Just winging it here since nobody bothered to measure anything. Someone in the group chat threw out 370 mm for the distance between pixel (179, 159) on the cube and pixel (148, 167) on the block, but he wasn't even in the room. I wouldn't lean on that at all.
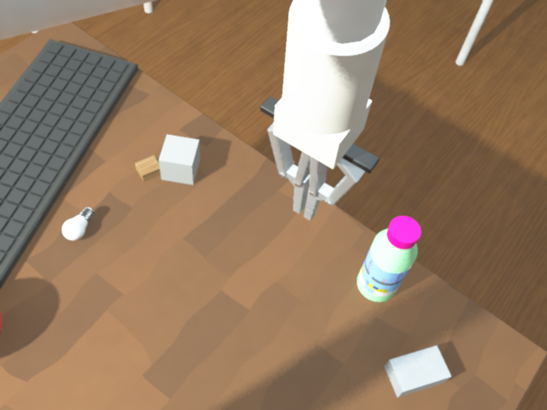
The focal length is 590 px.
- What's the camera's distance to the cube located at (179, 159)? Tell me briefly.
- Close to 686 mm.
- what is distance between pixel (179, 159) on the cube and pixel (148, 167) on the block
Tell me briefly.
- roughly 47 mm
